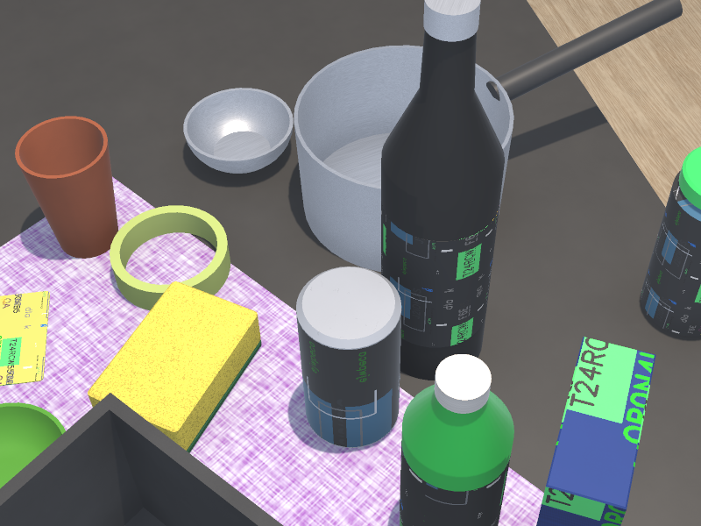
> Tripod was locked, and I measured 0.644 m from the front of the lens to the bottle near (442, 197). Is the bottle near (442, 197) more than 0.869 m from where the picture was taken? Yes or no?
No
